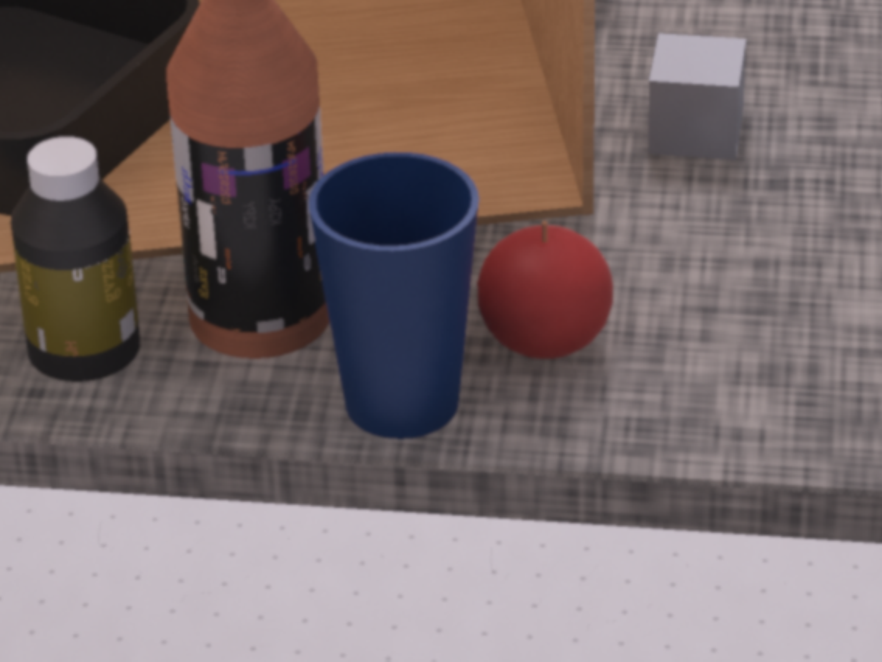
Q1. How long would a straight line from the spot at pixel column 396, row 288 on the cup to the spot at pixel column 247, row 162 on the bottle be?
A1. 0.1 m.

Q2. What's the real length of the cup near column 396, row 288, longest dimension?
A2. 0.12 m.

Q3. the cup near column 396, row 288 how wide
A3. 0.06 m.

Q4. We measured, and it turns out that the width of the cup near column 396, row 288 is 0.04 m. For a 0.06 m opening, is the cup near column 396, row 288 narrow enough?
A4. Yes.

